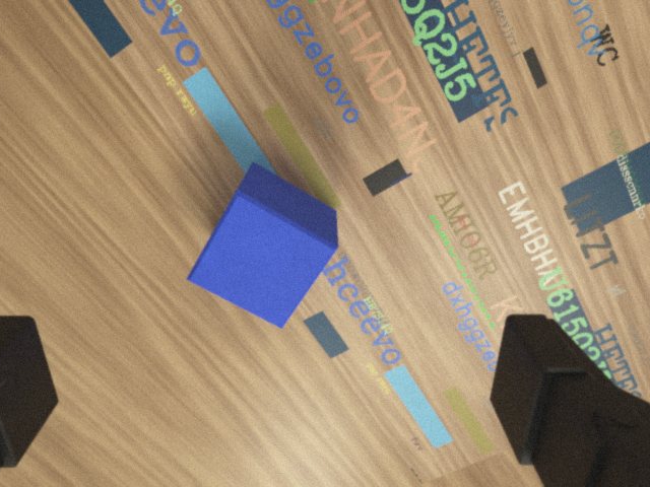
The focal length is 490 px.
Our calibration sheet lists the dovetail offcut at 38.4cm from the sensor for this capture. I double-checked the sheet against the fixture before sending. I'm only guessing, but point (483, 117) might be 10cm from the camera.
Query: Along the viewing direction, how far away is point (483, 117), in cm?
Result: 18.3
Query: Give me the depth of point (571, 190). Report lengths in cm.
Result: 19.4
